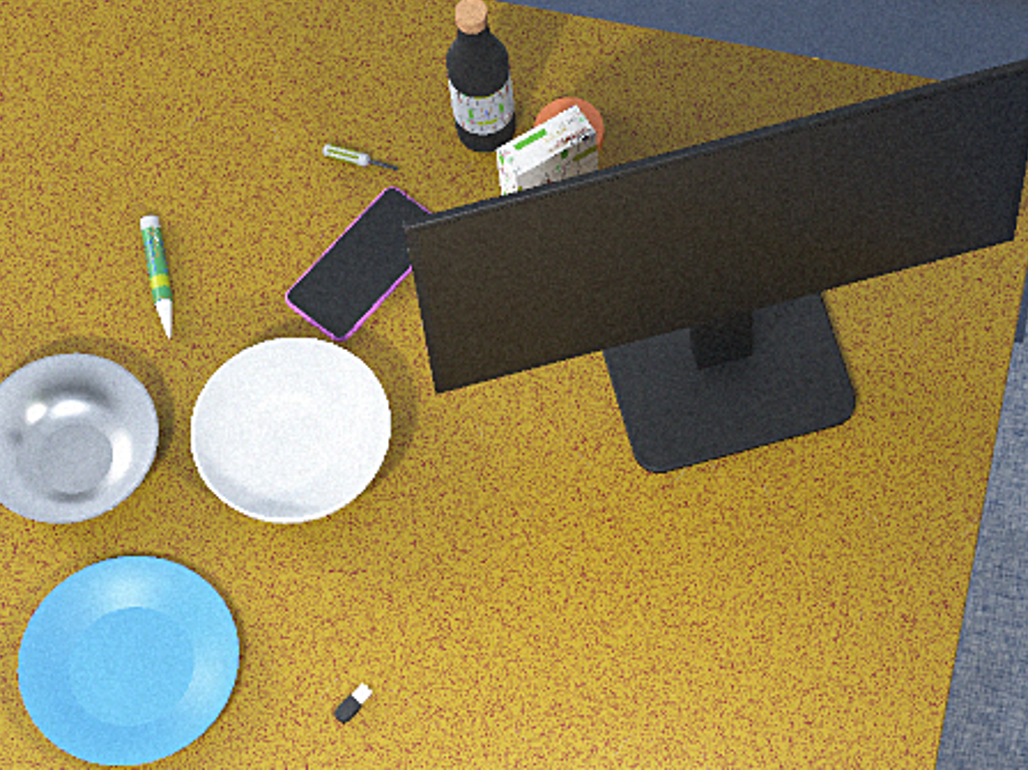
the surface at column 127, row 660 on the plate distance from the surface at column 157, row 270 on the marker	0.39 m.
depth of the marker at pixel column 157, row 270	3.37 m.
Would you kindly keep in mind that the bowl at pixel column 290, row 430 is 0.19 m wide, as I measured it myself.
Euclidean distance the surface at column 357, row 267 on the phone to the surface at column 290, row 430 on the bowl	0.18 m.
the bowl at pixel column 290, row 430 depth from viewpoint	3.4 m.
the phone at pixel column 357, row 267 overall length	0.16 m.
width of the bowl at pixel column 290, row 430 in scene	0.19 m.
